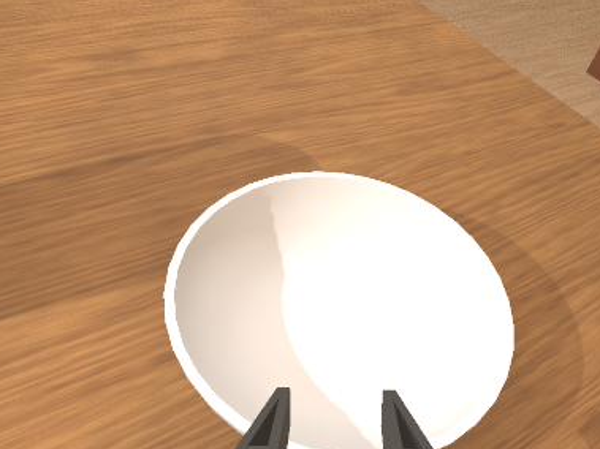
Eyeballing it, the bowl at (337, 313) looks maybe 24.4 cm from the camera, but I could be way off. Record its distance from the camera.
20.3 cm.
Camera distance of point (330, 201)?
22 cm.
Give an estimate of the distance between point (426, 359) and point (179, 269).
9.3 cm.
